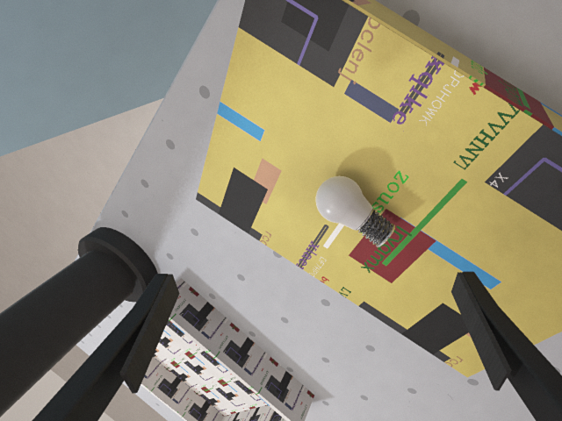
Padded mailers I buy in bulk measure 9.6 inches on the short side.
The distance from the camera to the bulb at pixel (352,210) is 5.8 inches.
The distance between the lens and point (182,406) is 19.3 inches.
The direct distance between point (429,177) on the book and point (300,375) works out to 11.4 inches.
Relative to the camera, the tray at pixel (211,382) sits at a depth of 18.2 inches.
